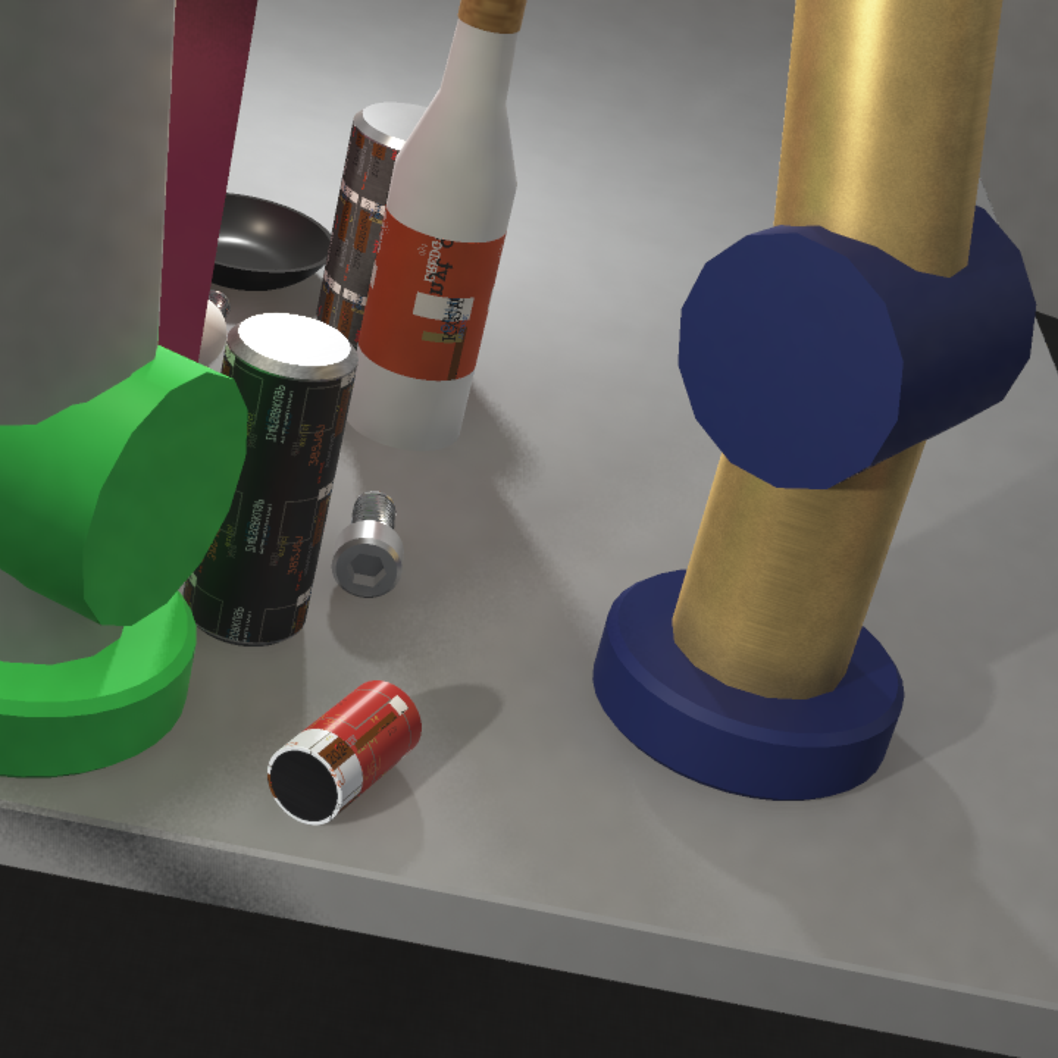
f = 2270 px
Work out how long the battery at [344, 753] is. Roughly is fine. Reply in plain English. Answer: Maybe 7 cm.
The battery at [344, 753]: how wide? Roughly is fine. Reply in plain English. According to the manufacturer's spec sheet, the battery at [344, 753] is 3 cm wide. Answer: No need to estimate: it's 3 cm.
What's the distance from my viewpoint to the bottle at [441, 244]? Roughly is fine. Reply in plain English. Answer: The camera is 100 cm from the bottle at [441, 244].
